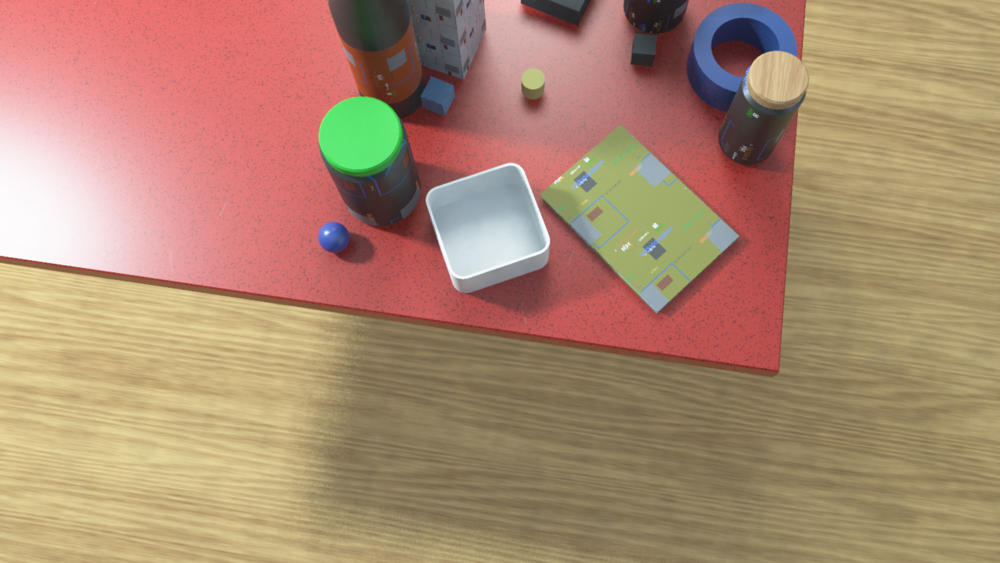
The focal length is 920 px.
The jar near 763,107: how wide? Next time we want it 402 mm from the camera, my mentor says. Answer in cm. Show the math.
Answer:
Distance from the camera ≈ 93.1 cm
Opposite edges: (735, 94), (790, 121)
Apparent size = √((790 - 735)² + (121 - 94)²) = 61 px
True size = distance from the camera × apparent size / focal length = 93.1 × 61 / 920 = 6.2 cm
